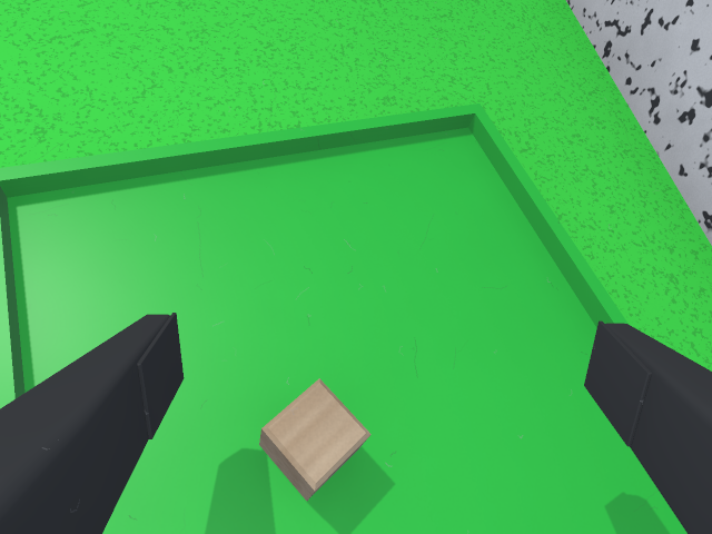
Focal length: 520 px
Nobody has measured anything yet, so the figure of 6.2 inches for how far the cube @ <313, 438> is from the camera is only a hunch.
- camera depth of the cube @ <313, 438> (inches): 5.1
